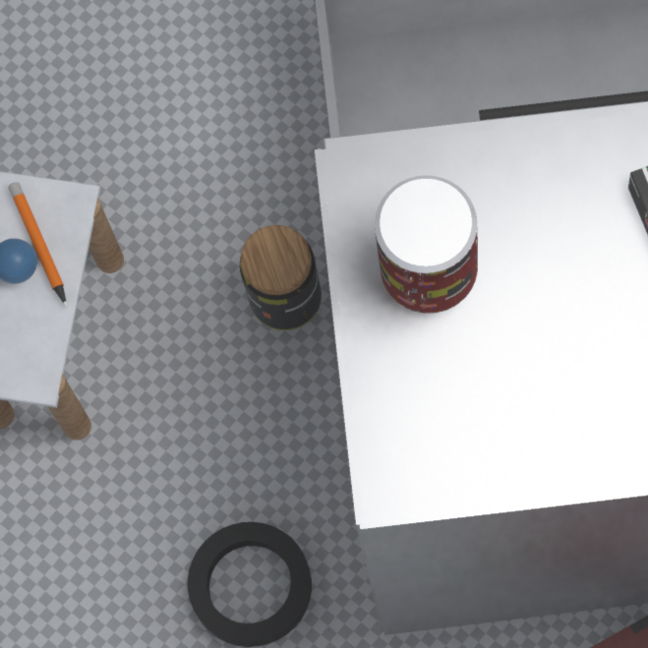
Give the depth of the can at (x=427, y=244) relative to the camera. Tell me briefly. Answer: Measured from the camera, the can at (x=427, y=244) is 188 centimetres away.
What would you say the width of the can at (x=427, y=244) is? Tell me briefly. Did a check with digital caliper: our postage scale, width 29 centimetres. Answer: The true width of the can at (x=427, y=244) is 7 centimetres.
